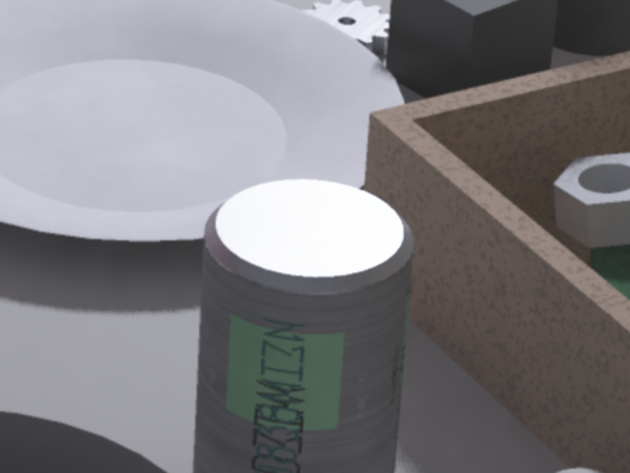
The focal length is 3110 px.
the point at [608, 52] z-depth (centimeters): 145.9
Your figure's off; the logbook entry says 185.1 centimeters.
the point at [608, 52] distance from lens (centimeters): 185.1
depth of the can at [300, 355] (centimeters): 136.9
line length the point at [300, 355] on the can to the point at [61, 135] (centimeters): 39.3
